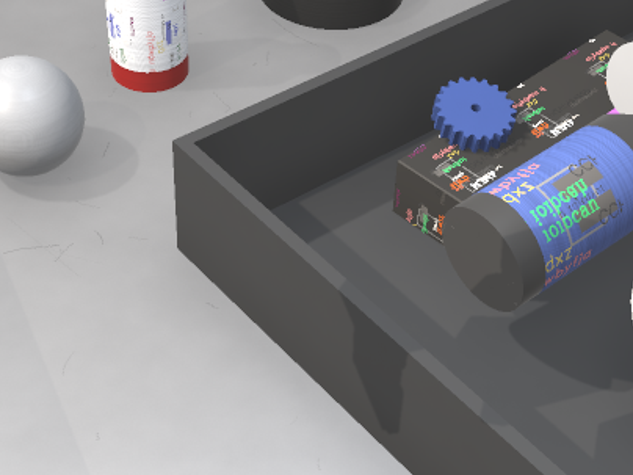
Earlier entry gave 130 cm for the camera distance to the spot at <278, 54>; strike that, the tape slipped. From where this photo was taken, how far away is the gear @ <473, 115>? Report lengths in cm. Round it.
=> 80 cm
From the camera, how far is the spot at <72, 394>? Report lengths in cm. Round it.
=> 71 cm
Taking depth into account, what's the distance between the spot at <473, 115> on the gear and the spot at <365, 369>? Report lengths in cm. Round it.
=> 19 cm
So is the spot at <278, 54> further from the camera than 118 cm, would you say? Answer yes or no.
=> no
